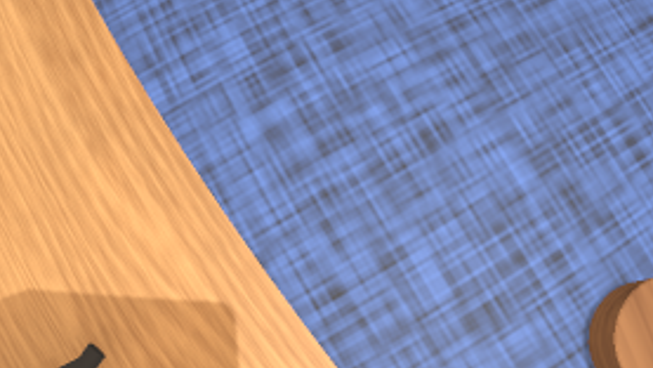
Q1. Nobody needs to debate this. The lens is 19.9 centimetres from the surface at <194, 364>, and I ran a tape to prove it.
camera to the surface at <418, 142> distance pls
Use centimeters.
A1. 21.5

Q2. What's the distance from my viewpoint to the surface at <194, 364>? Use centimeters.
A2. 19.9

